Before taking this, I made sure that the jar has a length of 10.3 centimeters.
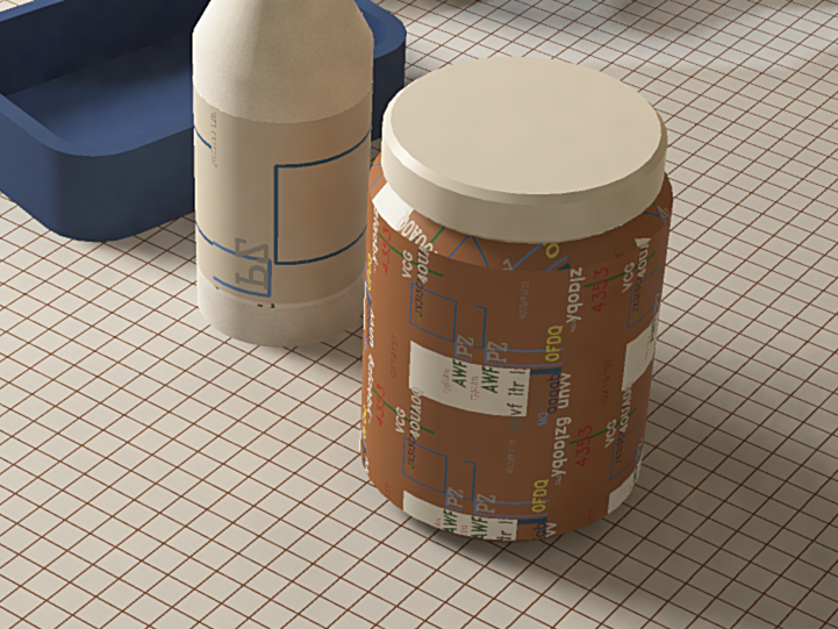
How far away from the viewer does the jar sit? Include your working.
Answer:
Real size = 10.3 cm, as given
Edge pixels: (509, 542), (524, 58)
Size in the image = sqrt((524 - 509)**2 + (542 - 58)**2) = 484 px
Focal length ~ 2420 px
Depth = focal length * real size / size in the image = 2420 * 10.3 / 484 = 51.5 cm
